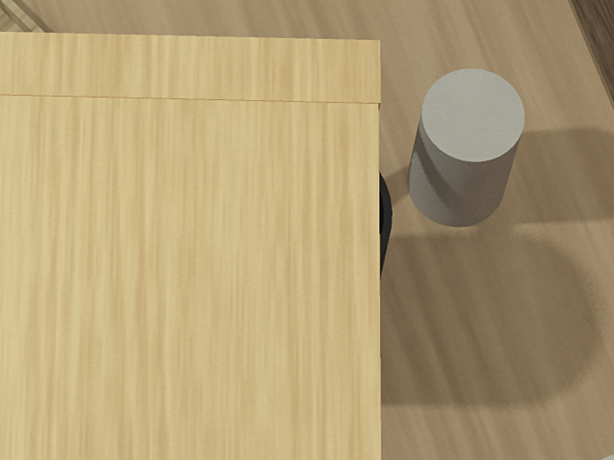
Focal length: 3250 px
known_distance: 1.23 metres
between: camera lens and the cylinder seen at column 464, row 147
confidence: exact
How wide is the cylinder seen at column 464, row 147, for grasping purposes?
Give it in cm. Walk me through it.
Depth ≈ 123.0 cm (as stated)
Edge pixels: (417, 134), (512, 161)
Span in the image = √((512 − 417)² + (161 − 134)²) = 99 px
True span = depth × span in the image / focal length = 123.0 × 99 / 3250 = 3.7 cm
